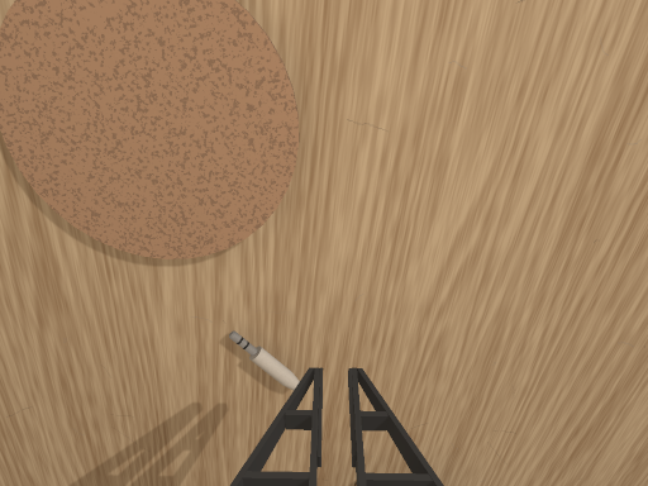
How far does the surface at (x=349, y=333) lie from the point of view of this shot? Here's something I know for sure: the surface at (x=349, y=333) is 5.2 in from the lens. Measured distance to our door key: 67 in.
5.2 in

